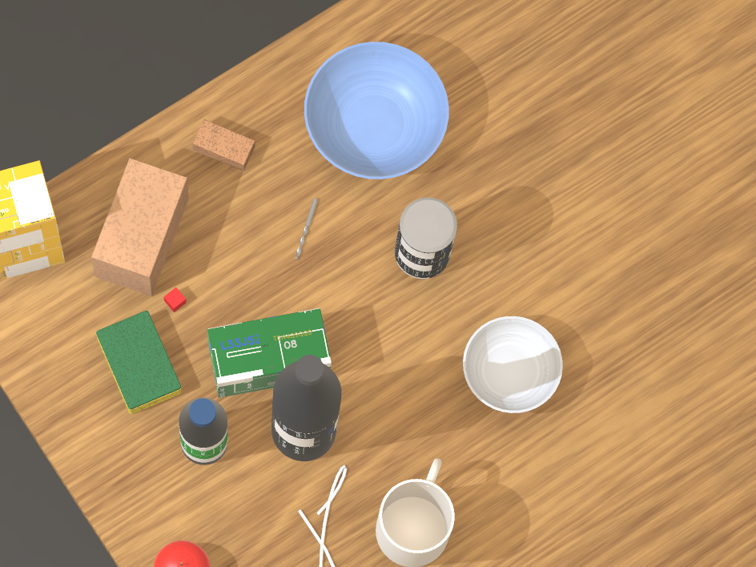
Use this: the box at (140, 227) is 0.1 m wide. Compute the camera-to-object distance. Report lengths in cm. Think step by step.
Physical span = 10.0 cm (as stated)
Endpoints: (108, 214), (173, 239)
Span in pixels = √((173 − 108)² + (239 − 214)²) = 70 px
Focal length ≈ 2930 px
Depth = focal length × physical span / span in pixels = 2930 × 10.0 / 70 = 418.6 cm
